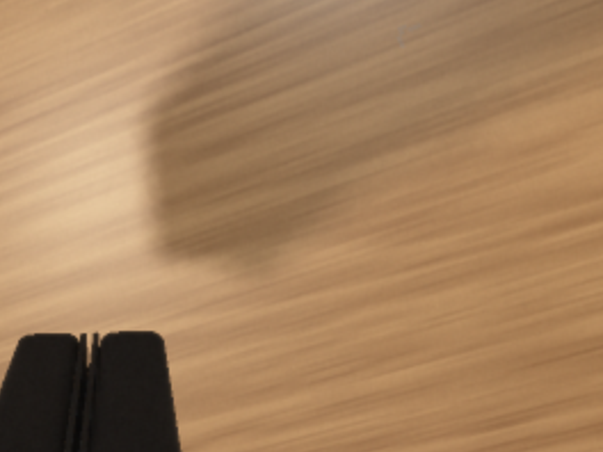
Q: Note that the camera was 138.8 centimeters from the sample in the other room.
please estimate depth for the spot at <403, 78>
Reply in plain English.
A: Roughly 14.5 centimeters from the viewpoint.
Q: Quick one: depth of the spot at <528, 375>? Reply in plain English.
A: The depth is 16.4 centimeters.
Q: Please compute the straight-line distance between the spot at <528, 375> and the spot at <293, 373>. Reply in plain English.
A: About 3.3 centimeters.
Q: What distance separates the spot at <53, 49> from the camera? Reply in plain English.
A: Roughly 14.7 centimeters from the viewpoint.
